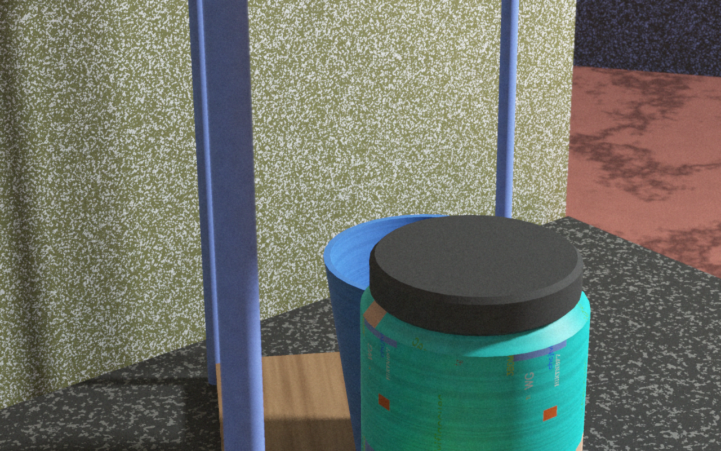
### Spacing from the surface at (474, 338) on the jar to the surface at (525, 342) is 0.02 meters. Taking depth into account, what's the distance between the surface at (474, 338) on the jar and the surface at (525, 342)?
0.02 meters

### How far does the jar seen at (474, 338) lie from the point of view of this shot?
0.57 meters

